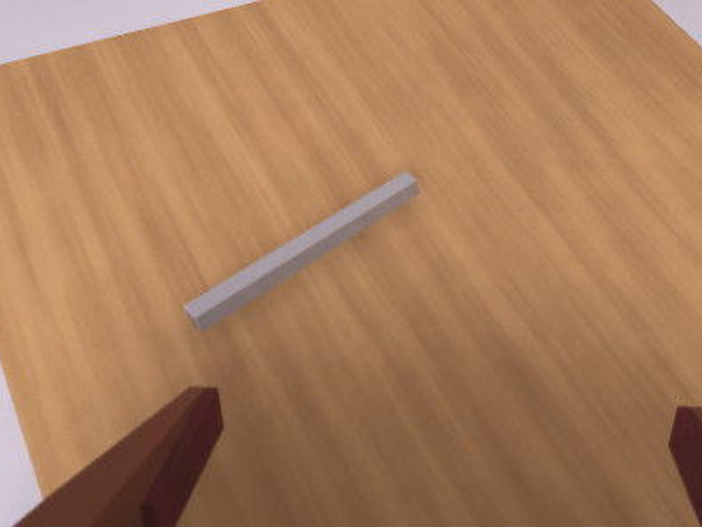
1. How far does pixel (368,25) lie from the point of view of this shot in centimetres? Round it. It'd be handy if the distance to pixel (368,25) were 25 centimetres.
Roughly 21 centimetres from the viewpoint.
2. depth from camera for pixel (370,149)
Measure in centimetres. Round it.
Close to 18 centimetres.
